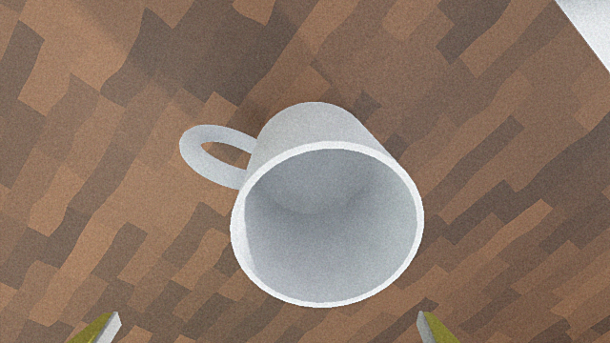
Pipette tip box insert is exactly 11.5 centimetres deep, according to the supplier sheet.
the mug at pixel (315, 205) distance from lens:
23.5 centimetres
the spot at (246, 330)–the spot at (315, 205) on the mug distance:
14.4 centimetres
